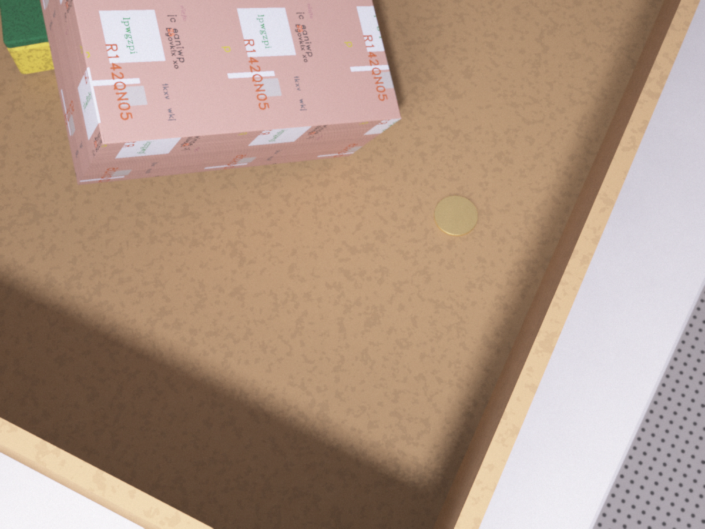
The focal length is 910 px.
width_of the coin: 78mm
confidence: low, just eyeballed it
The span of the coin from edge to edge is 25mm.
